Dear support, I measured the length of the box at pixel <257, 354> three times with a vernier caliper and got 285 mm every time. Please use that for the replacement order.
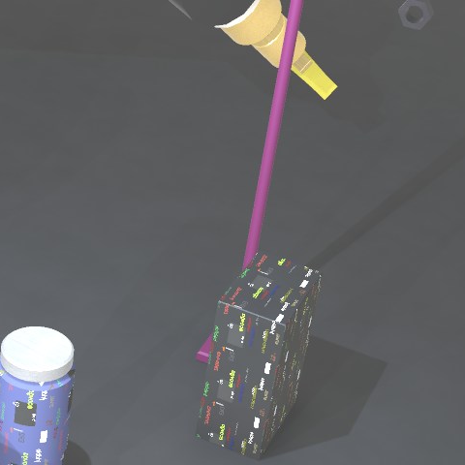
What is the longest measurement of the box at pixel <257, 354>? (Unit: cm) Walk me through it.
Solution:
Physical span ≈ 28.5 cm (given)
Answer: 28.5 cm
